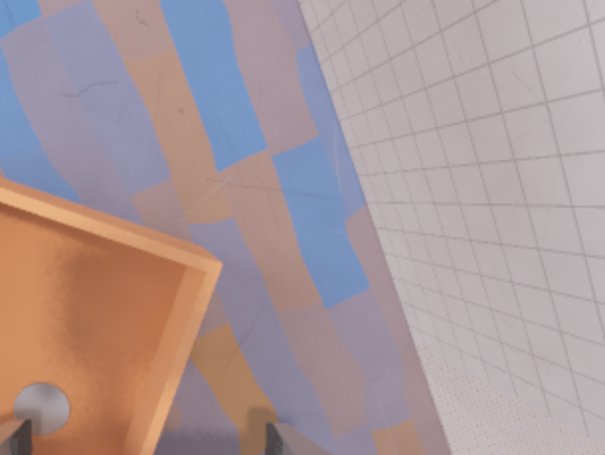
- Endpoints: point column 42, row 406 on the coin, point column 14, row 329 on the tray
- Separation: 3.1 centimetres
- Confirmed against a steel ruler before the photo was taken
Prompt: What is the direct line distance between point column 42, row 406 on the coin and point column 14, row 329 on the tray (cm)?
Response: 3.1

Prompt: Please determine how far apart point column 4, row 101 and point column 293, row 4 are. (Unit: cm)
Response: 10.5

